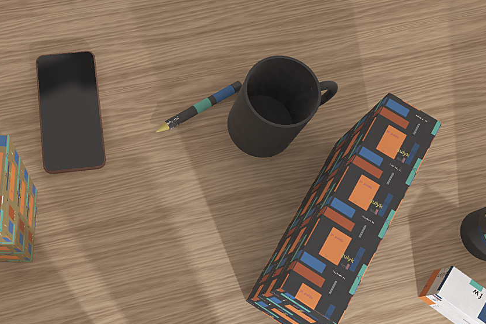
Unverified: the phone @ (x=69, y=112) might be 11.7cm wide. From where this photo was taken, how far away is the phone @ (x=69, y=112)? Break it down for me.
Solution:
Physical size ≈ 7.2 cm
Opposite edges: (39, 115), (100, 109)
Size in pixels = √((100 − 39)² + (115 − 109)²) = 61 px
Focal length ≈ 640 px
Depth = focal length × physical size / size in pixels = 640 × 7.2 / 61 = 75.5 cm
